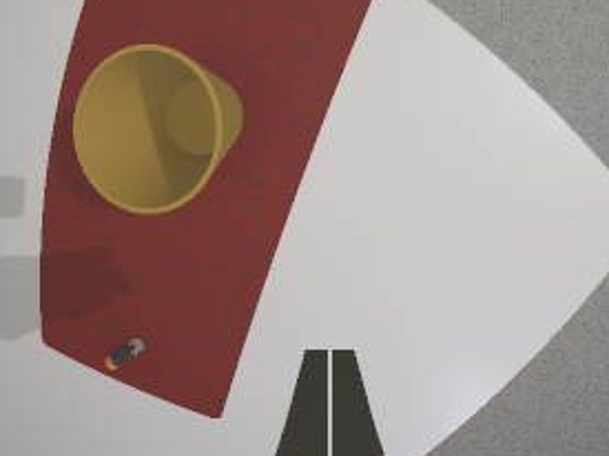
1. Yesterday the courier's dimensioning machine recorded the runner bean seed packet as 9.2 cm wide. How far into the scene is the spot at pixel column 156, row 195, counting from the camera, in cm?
21.7 cm
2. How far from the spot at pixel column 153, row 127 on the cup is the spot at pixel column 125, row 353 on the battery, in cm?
21.3 cm
